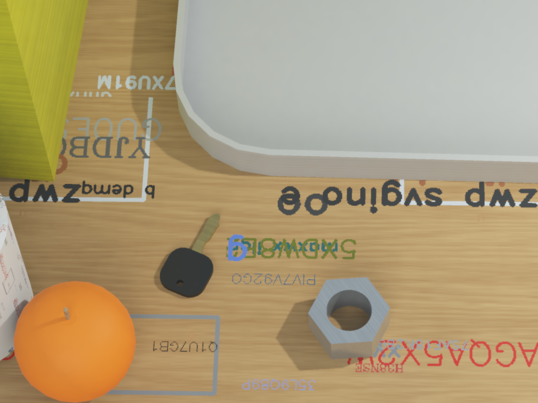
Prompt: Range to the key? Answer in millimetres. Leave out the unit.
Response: 1184

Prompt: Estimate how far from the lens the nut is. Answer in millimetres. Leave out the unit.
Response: 1162

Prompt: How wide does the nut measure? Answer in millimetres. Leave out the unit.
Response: 44

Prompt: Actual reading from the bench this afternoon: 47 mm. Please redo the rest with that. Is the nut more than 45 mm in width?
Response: yes

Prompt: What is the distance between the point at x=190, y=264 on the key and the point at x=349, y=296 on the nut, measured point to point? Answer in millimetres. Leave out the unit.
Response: 98

